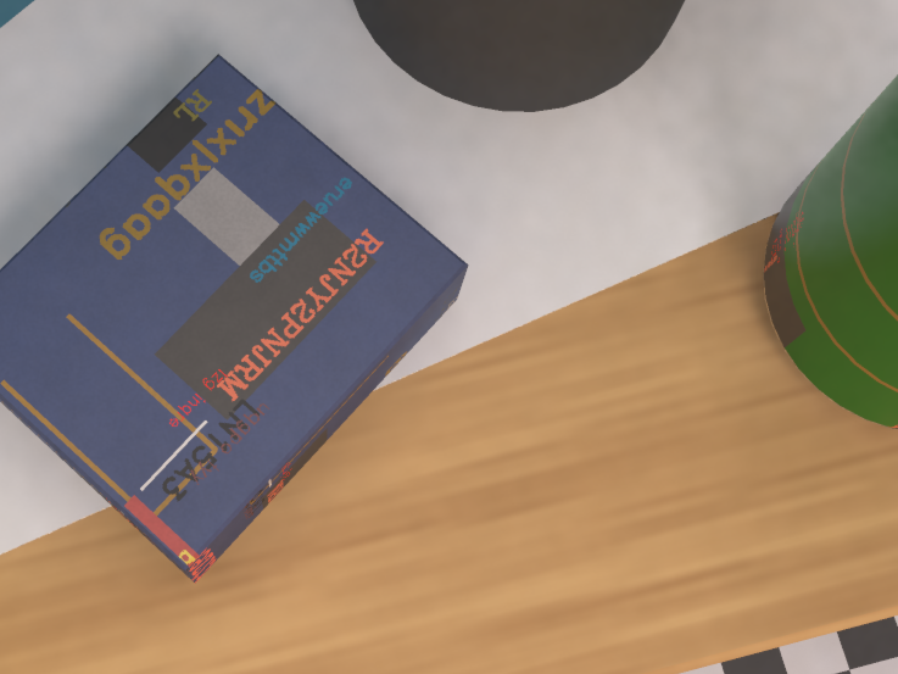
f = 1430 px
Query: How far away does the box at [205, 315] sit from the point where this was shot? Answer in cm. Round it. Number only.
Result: 29
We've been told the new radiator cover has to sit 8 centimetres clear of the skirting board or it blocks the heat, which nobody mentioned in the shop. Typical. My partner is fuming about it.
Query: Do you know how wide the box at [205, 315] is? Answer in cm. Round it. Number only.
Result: 8
